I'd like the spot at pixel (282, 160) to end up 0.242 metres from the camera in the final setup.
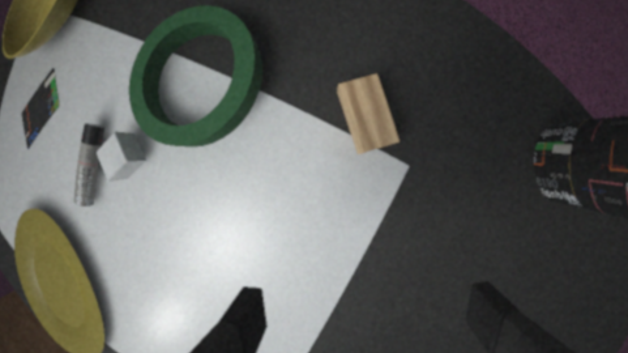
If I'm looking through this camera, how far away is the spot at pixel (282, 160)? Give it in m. 0.197
